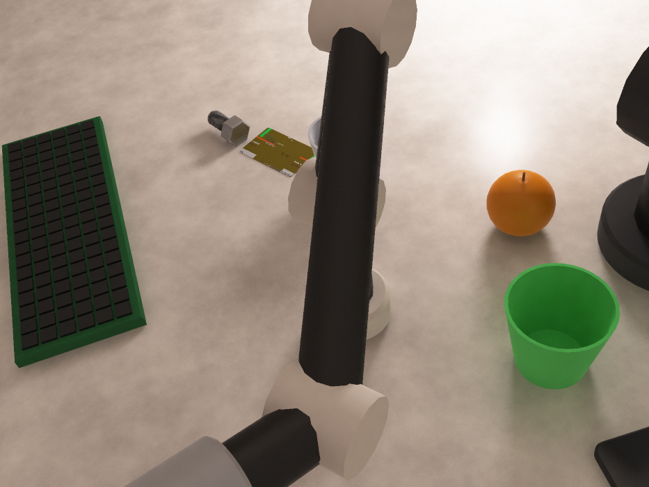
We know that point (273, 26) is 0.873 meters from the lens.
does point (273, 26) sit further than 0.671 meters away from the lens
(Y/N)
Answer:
Y
